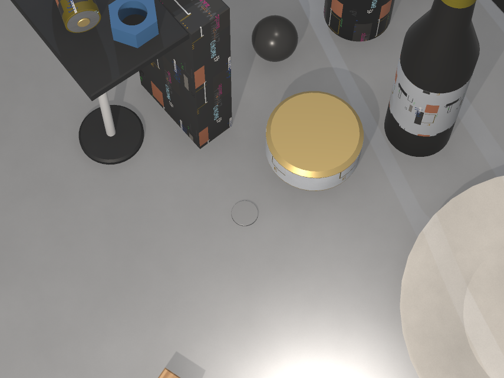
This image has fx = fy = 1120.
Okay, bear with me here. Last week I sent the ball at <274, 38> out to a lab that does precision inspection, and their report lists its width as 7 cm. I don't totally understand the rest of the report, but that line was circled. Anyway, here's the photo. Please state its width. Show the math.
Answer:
Real size = 7.0 cm, as given
So the width is 7.0 cm.
